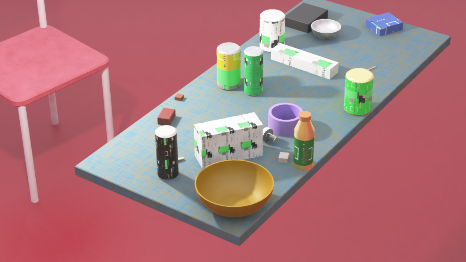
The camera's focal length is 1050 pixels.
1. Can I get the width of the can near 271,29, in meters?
It measures about 0.07 m.
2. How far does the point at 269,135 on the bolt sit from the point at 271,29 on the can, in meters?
About 0.48 m.
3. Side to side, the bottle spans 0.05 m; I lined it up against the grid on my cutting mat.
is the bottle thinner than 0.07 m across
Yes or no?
yes
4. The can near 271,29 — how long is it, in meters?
0.12 m end to end.
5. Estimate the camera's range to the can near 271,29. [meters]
The depth is 3.13 m.
